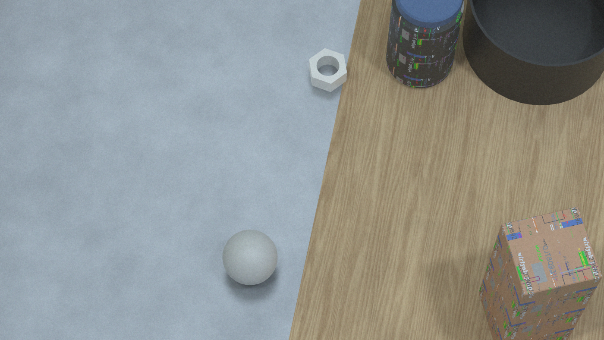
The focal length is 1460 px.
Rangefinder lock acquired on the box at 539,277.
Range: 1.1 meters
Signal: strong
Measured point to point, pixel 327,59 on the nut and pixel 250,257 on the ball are 0.2 meters apart.
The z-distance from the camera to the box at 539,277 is 1.1 meters.
